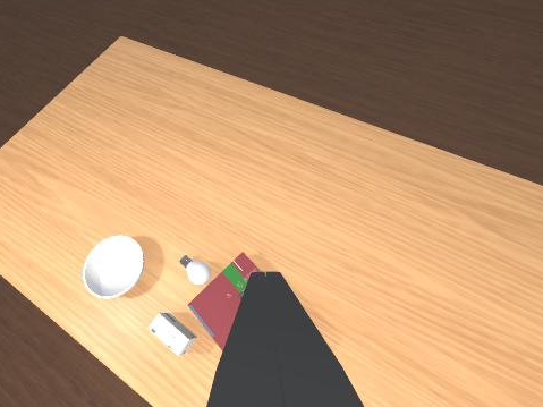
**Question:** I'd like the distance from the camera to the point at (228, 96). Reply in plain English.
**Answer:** Looks like 605 mm.

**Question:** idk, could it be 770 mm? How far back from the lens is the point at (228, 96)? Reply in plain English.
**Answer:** The camera is 605 mm from the point at (228, 96).

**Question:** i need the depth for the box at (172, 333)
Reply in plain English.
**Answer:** That's 380 mm.

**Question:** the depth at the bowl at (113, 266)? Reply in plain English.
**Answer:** Looks like 454 mm.

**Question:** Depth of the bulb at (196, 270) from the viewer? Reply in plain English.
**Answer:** Estimated at 421 mm.

